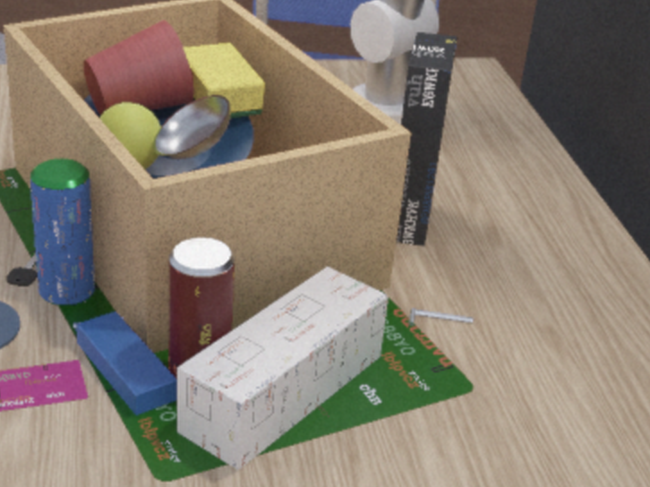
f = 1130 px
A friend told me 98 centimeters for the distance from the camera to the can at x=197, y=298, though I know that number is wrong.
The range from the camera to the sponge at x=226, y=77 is 118 centimeters.
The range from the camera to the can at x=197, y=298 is 89 centimeters.
